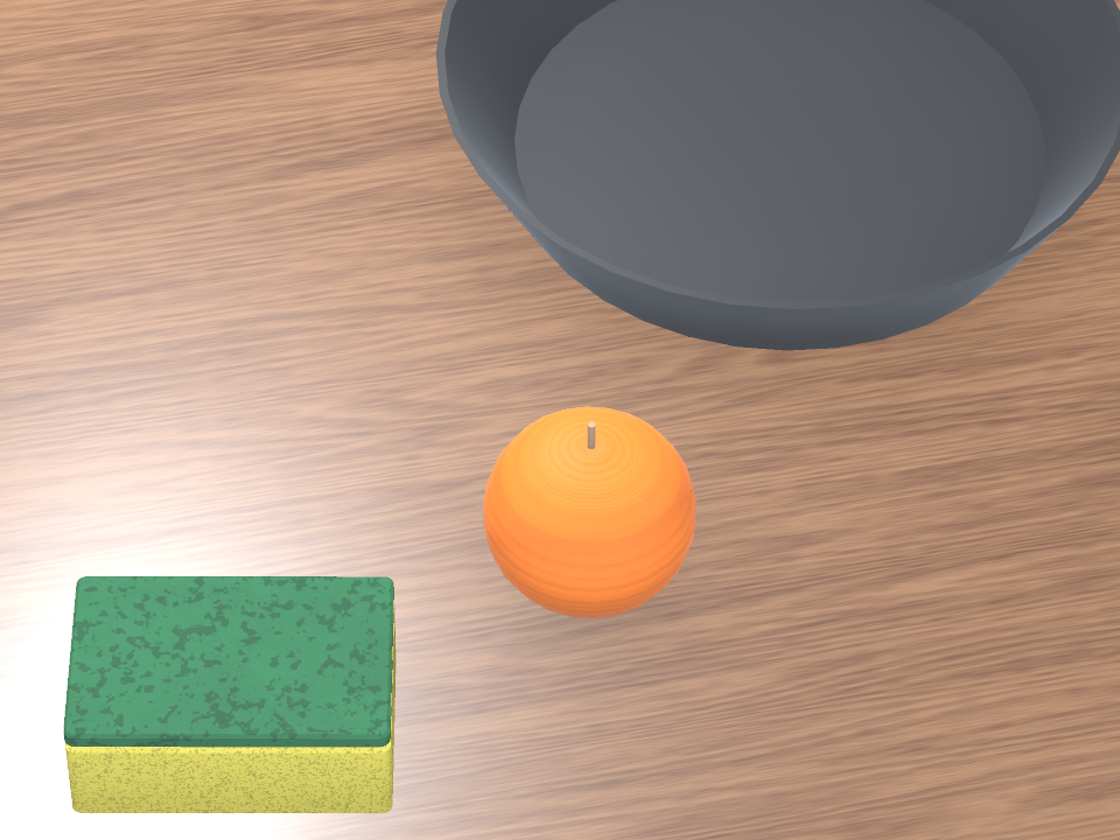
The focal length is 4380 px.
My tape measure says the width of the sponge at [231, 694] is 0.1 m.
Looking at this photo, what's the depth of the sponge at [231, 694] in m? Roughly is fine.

It's 1.3 m away.

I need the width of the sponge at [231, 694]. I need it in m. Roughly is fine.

No need to estimate: it's 0.1 m.

